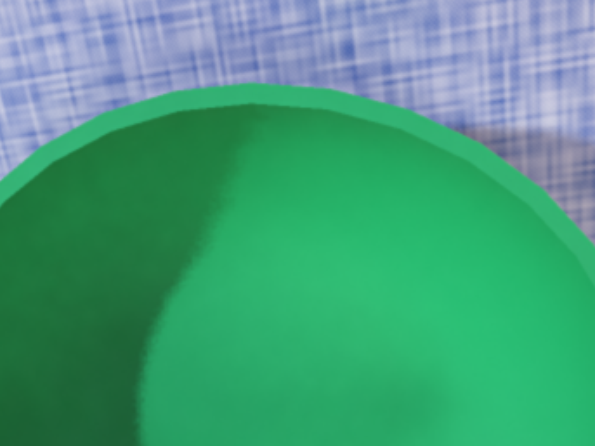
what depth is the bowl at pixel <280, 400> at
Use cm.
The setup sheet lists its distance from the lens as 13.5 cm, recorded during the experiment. 13.5 cm
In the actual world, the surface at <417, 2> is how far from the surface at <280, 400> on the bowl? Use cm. 8.2 cm
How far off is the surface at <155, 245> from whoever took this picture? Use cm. 12.5 cm
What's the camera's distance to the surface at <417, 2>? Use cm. 11.9 cm
